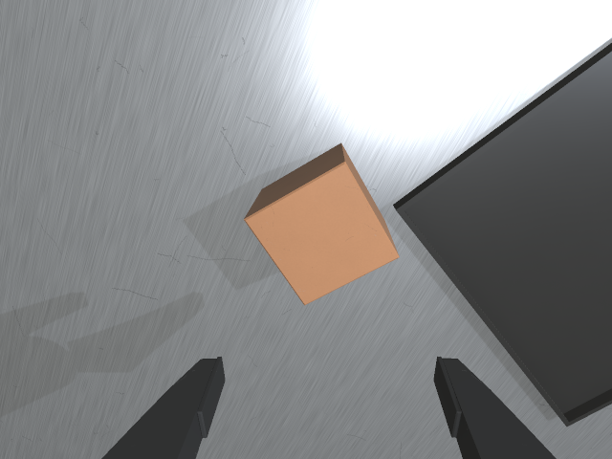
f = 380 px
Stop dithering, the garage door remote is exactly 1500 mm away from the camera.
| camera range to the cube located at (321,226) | 181 mm. |
